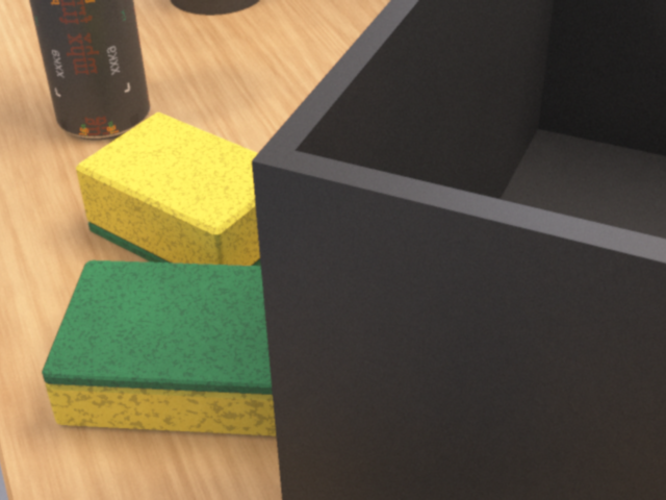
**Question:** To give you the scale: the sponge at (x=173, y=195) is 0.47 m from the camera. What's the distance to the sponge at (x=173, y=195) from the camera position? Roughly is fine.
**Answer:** 0.47 m

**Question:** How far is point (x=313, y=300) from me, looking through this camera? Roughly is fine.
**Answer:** 0.29 m

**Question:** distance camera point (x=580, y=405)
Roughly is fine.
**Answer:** 0.27 m

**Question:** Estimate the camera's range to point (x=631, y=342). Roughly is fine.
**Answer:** 0.25 m

